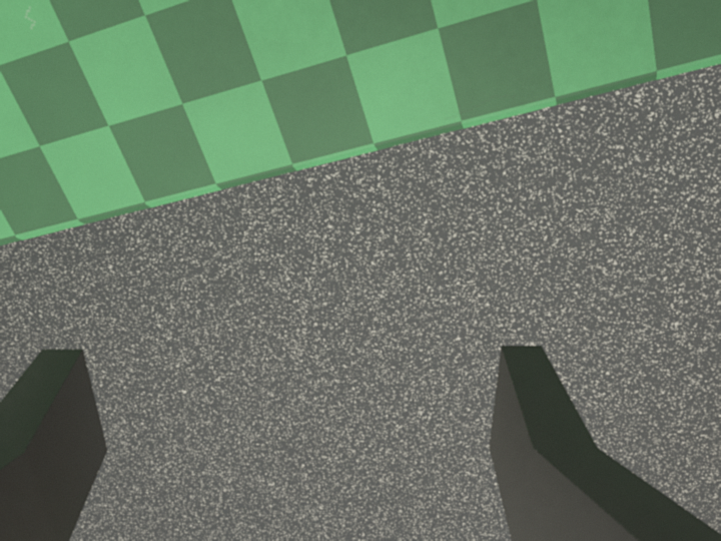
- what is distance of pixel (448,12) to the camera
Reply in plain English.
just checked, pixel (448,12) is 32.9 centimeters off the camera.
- In camera coordinates, pixel (448,12) has a depth of 32.9 centimeters.
